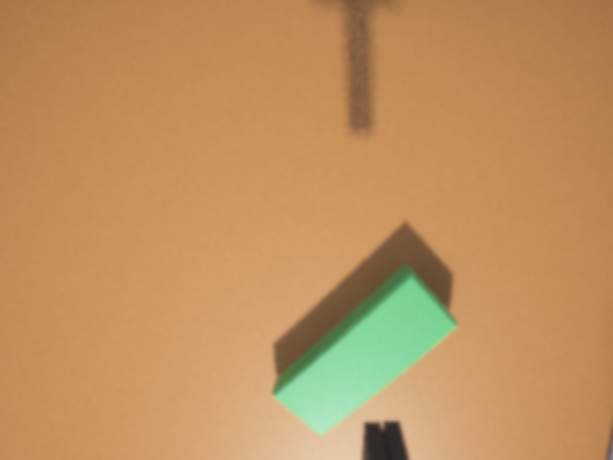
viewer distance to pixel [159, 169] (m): 0.172
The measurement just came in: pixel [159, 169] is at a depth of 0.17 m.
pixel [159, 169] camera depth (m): 0.17
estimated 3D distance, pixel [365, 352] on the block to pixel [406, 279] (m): 0.033
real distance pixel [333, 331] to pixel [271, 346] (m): 0.029
